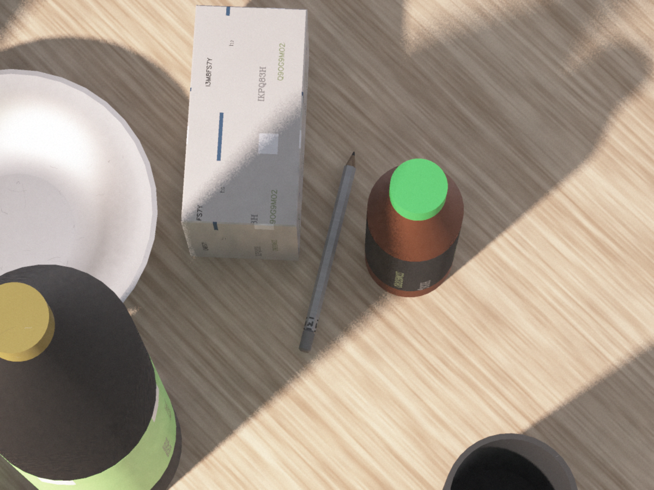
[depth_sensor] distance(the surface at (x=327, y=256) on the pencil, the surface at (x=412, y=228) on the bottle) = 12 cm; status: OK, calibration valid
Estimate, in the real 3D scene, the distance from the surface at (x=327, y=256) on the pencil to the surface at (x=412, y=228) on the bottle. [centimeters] 12
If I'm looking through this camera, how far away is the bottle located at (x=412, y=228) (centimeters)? 100.2
